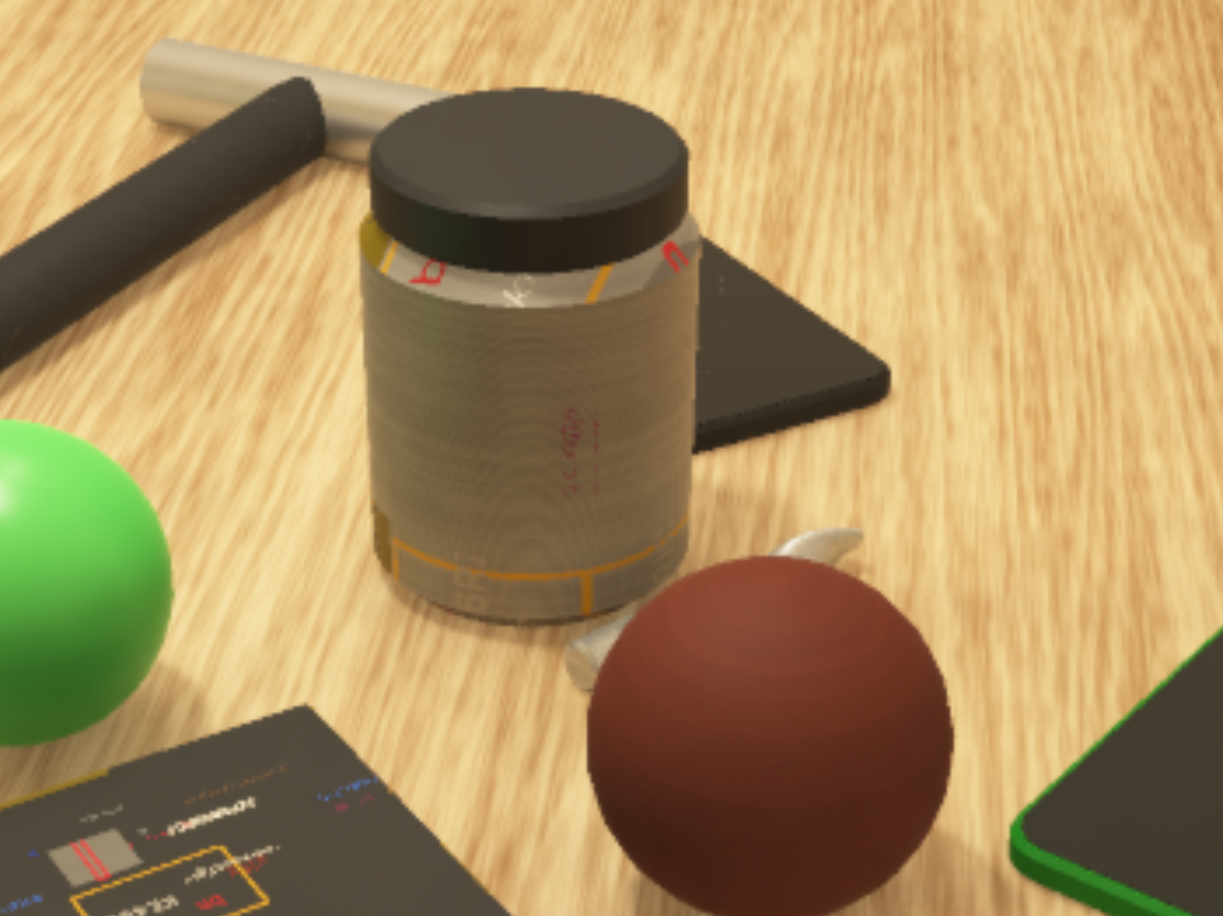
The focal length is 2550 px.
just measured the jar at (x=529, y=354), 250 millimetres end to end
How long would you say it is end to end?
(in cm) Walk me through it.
True span ~ 25.0 cm (given)
No estimate is needed, so the answer is 25.0 cm.
